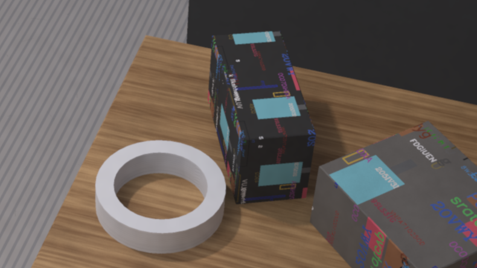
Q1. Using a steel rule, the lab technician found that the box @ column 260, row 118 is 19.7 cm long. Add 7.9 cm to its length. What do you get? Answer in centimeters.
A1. That comes to 27.6 cm.

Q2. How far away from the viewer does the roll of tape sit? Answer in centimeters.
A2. The depth is 132.1 cm.

